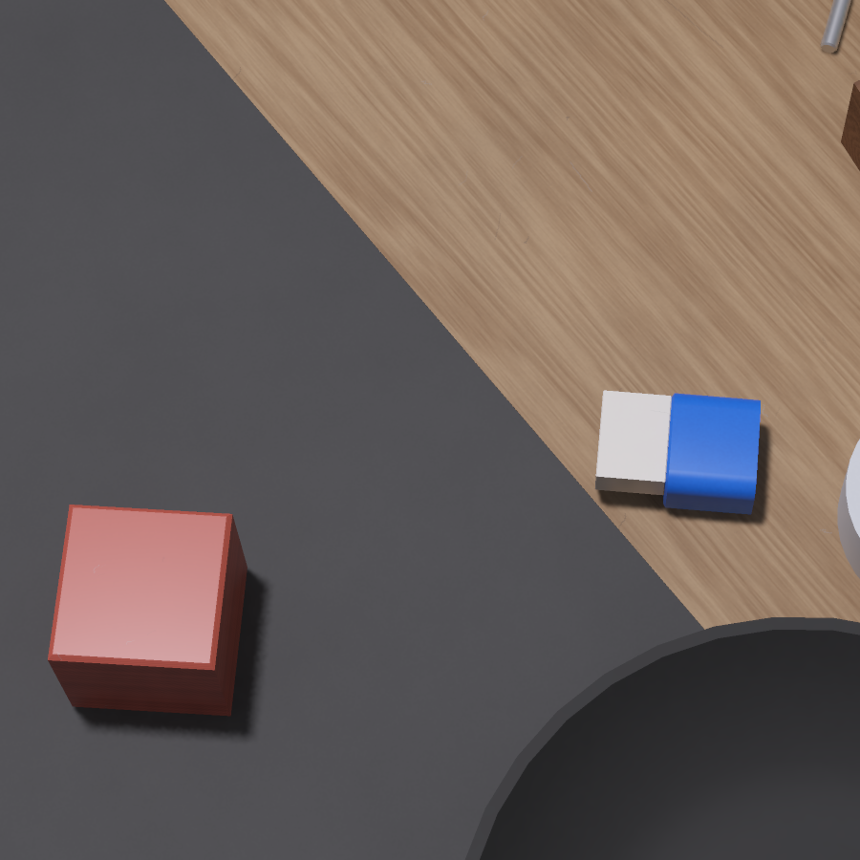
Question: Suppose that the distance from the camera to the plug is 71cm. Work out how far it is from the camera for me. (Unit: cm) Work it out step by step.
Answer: Distance ≈ 71.0 cm (from the question)
There's nothing to calculate: the depth is 71.0 cm.
